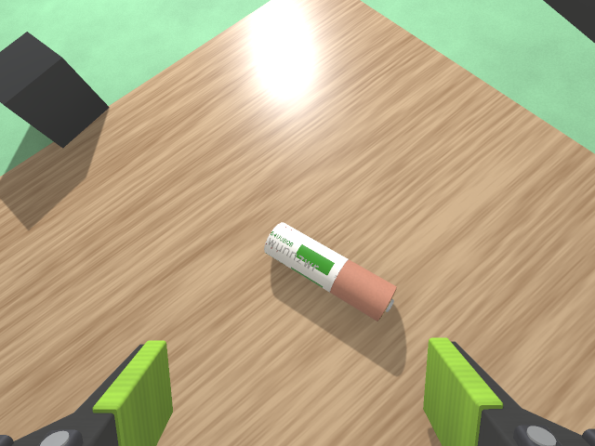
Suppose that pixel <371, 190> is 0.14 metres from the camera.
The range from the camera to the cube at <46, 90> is 0.15 metres.
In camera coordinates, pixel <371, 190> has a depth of 0.14 metres.
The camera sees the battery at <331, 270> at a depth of 0.11 metres.
